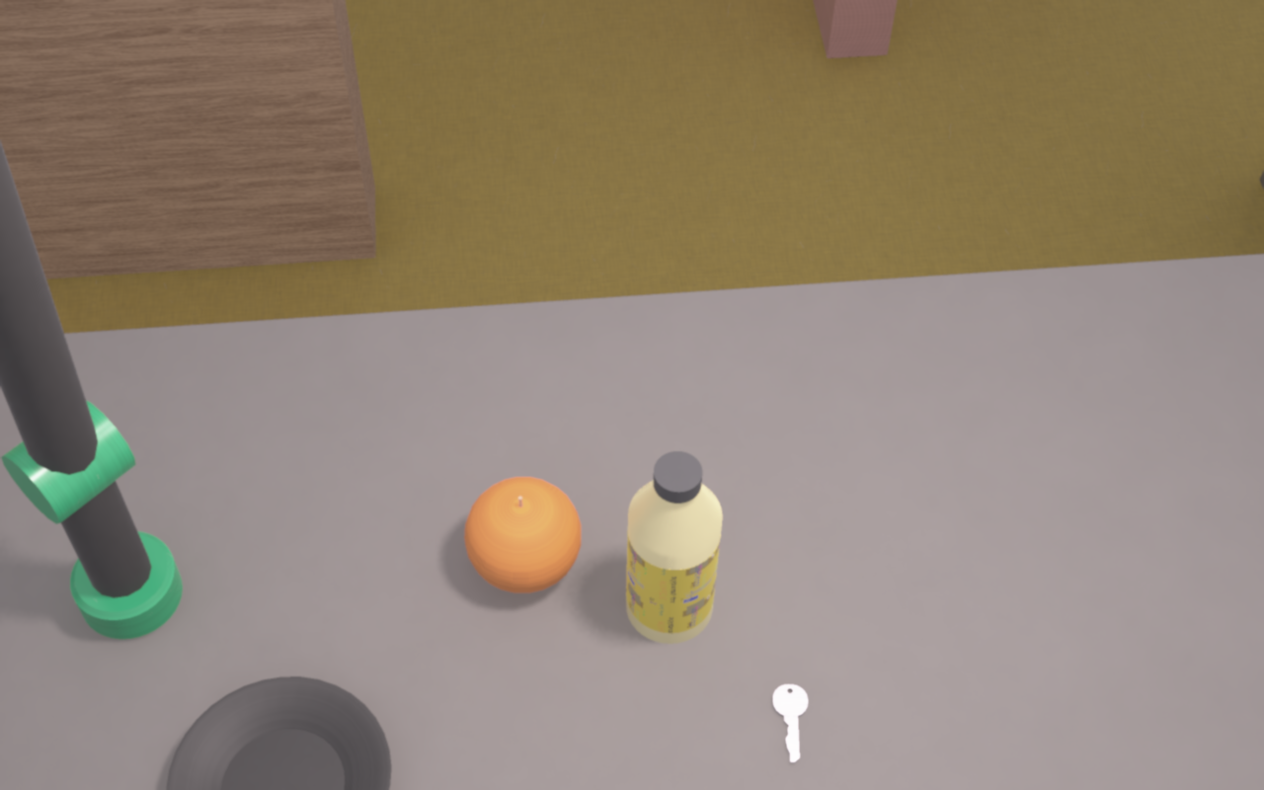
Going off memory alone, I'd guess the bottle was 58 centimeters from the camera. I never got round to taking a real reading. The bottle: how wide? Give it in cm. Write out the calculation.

Depth ≈ 104.7 cm
Edge pixels: (627, 545), (718, 549)
Apparent span = √((718 − 627)² + (549 − 545)²) = 91 px
Focal length ≈ 1650 px
Actual span = depth × apparent span ÷ focal length = 104.7 × 91 ÷ 1650 = 5.8 cm
